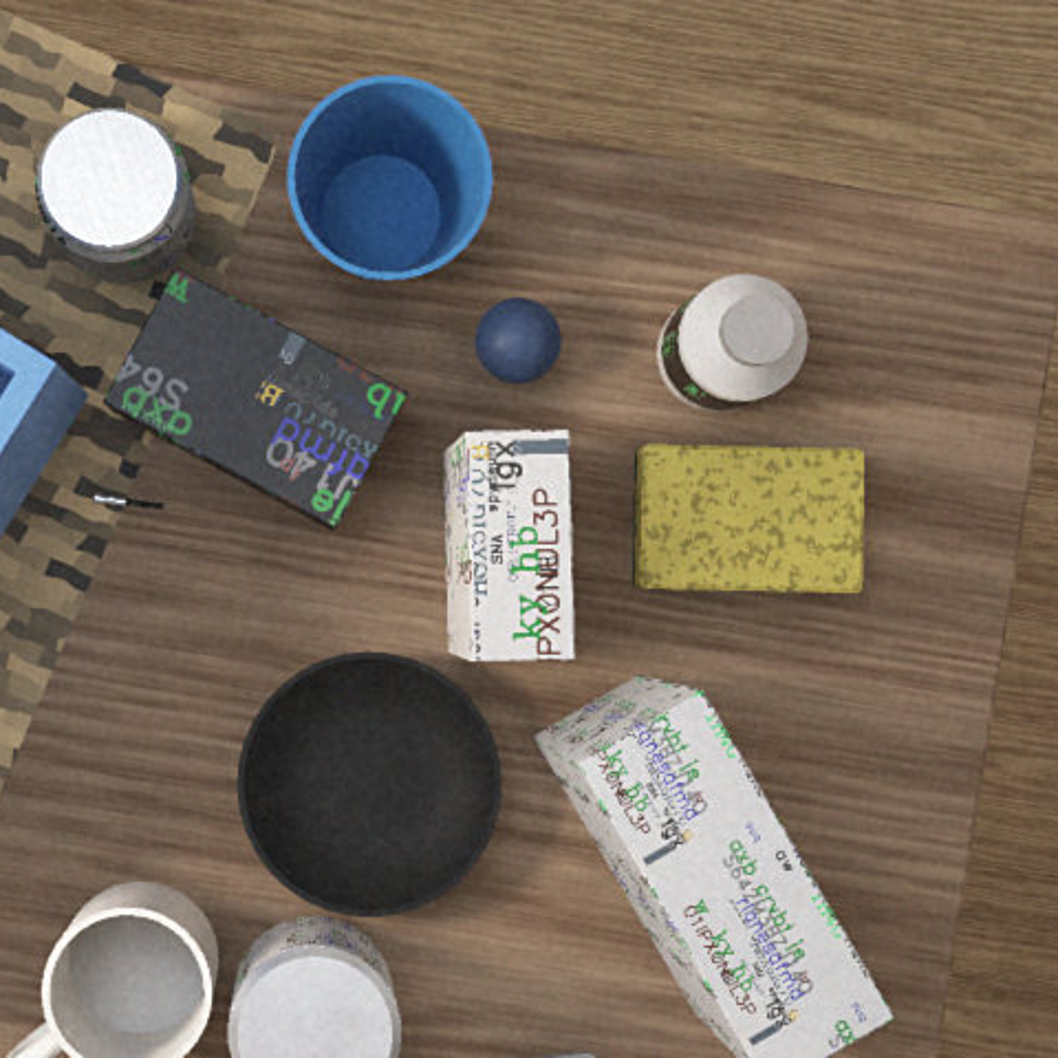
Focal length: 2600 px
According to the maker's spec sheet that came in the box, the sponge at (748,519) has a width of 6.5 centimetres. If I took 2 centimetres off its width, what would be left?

4.5 centimetres

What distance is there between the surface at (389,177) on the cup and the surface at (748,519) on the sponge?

23.2 centimetres

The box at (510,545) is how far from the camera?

106.2 centimetres

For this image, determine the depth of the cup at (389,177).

122.9 centimetres

